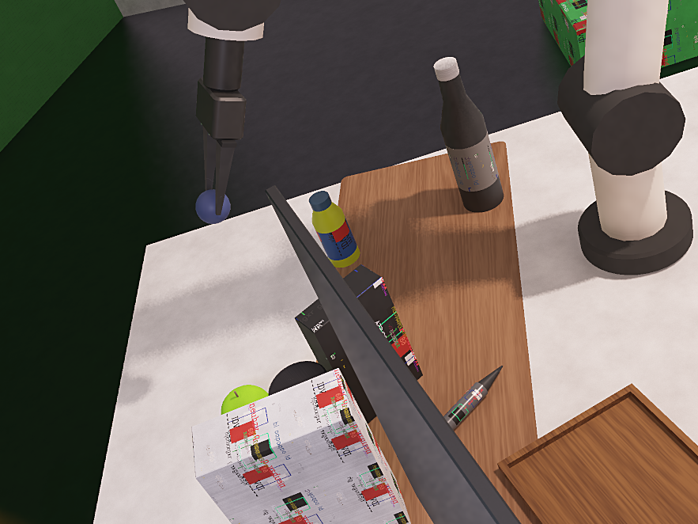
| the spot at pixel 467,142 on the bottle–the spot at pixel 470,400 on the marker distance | 36.7 cm. |
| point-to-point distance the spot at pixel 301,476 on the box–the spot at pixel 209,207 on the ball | 32.6 cm. |
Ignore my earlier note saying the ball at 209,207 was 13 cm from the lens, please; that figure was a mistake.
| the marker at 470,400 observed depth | 93.2 cm. |
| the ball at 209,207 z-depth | 91.8 cm. |
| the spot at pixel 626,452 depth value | 83.9 cm. |
